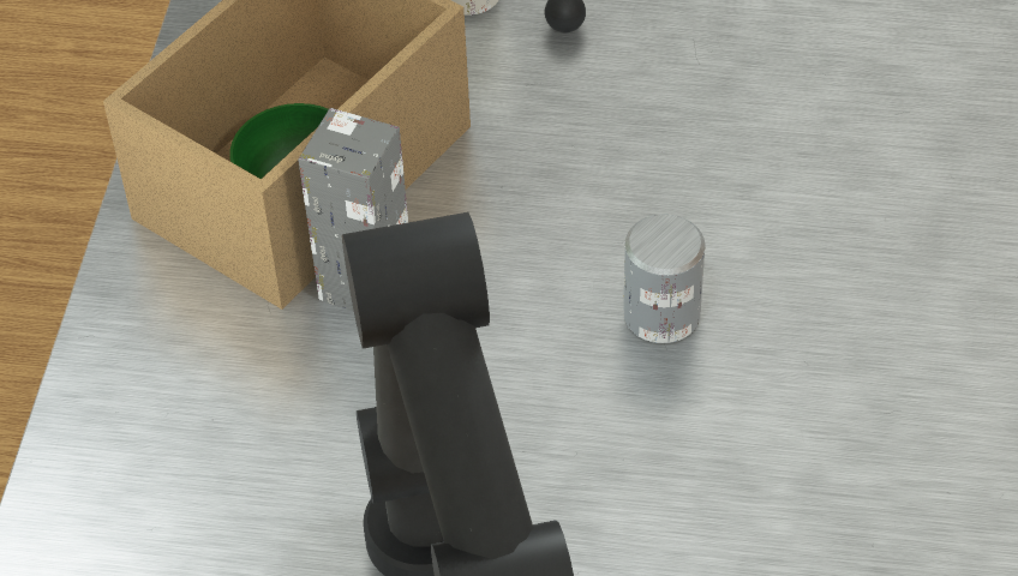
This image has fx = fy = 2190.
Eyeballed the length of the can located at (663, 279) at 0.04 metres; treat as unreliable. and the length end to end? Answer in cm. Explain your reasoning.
Distance ~ 205.1 cm
Edge pixels: (662, 342), (665, 215)
Span in pixels = sqrt((665 - 662)**2 + (342 - 215)**2) = 127 px
Physical span = distance * span in pixels / focal length = 205.1 * 127 / 2190 = 11.9 cm
